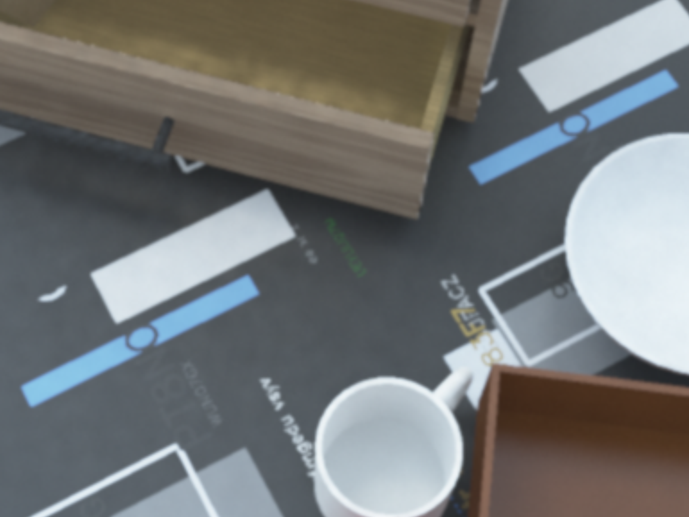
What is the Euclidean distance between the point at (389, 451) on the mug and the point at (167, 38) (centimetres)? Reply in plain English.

33.7 centimetres or so.

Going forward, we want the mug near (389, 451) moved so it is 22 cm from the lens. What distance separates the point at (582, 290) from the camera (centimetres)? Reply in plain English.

I'd say 90 centimetres.

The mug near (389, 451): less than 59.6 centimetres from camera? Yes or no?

No

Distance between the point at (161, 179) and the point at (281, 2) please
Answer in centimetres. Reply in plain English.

About 16.1 centimetres apart.

